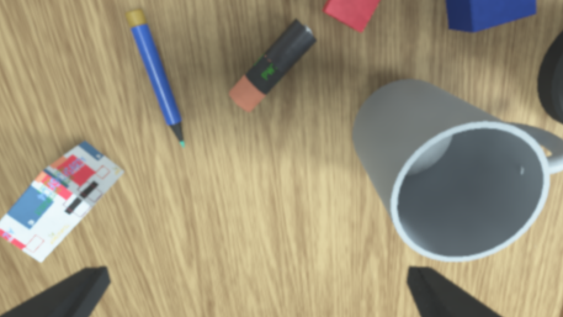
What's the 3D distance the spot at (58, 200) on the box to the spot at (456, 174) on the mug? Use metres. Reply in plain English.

Roughly 0.278 m in a straight line.

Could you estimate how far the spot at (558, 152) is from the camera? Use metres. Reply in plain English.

Estimated at 0.214 m.

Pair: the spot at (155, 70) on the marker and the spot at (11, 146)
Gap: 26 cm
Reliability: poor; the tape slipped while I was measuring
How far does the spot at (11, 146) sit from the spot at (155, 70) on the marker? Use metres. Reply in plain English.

Estimated: 0.139 m.

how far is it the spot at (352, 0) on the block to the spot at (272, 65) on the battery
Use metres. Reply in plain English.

They're about 0.066 m apart.

